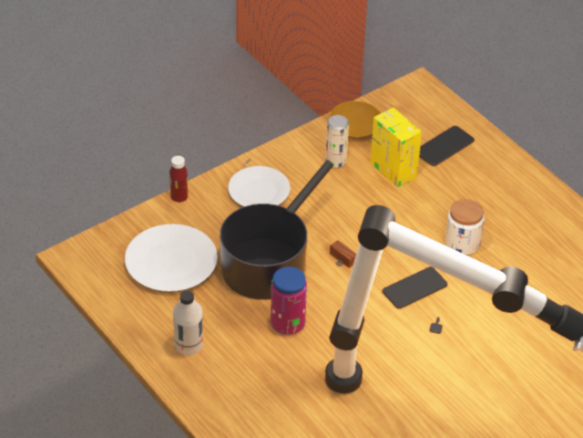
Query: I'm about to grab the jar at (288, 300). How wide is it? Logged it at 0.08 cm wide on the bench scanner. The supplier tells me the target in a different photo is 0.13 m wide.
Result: About 0.08 m, going by the photo. Is 0.08 cm a typo?
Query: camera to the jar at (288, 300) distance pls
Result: 3.62 m
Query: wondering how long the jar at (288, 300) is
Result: 0.16 m
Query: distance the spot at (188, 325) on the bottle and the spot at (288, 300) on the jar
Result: 0.23 m
